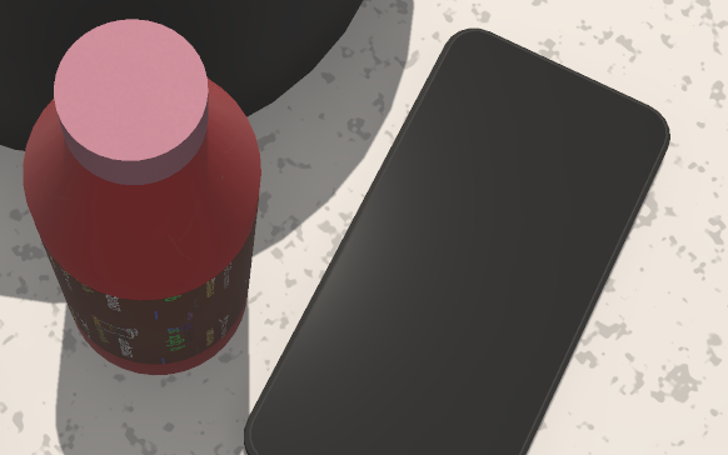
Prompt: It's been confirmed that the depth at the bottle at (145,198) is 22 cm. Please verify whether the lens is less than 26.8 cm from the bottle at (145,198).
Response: yep

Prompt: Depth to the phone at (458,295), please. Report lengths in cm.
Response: 32.2 cm

